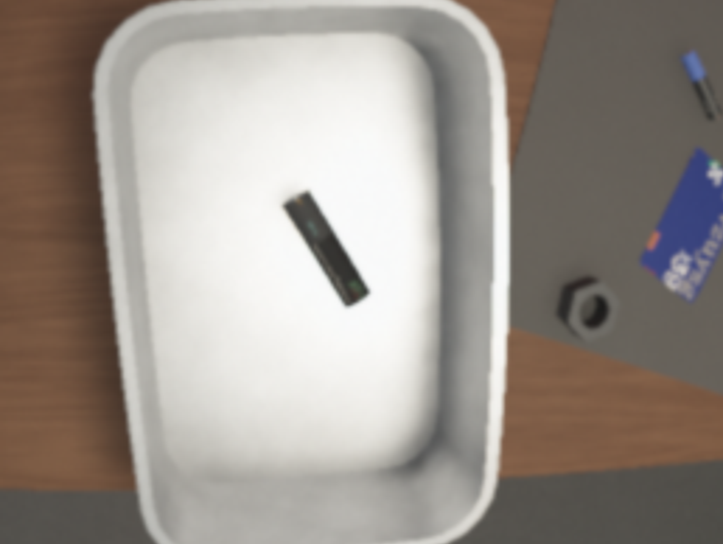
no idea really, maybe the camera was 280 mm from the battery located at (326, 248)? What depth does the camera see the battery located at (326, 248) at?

Roughly 366 mm from the viewpoint.

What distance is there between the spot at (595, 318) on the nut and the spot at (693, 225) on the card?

The distance is about 94 mm.

